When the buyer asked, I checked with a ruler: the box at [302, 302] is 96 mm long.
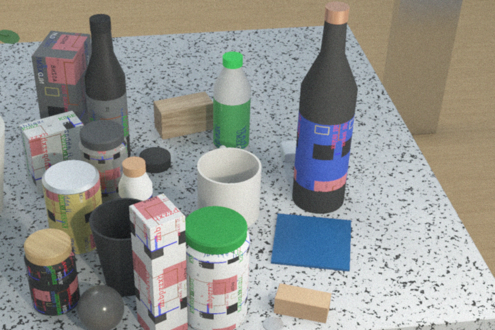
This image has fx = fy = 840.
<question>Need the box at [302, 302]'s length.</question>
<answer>Along its longest axis, the box at [302, 302] measures 96 mm.</answer>
